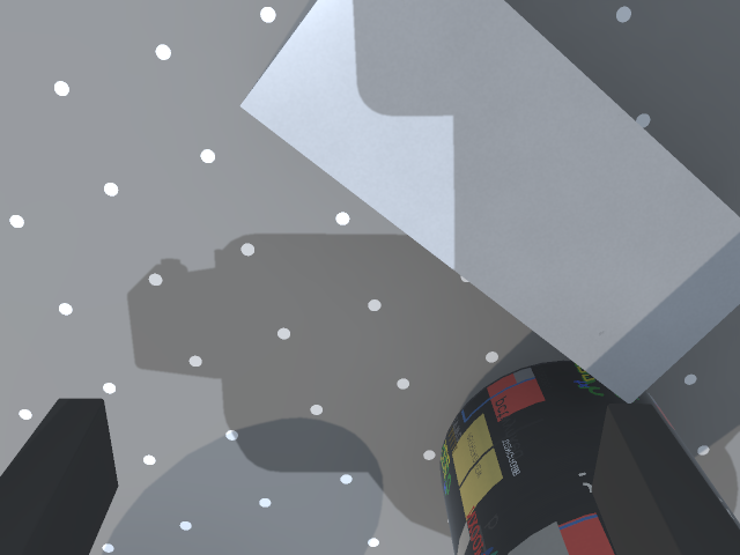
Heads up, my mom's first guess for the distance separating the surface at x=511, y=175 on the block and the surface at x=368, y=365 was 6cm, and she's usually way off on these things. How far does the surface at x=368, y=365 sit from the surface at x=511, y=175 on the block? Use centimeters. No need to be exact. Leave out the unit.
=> 8
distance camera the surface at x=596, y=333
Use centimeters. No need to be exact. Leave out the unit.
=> 17
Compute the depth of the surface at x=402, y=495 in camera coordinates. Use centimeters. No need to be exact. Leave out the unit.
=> 22
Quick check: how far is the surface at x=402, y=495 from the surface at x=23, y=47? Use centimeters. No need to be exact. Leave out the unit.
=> 16
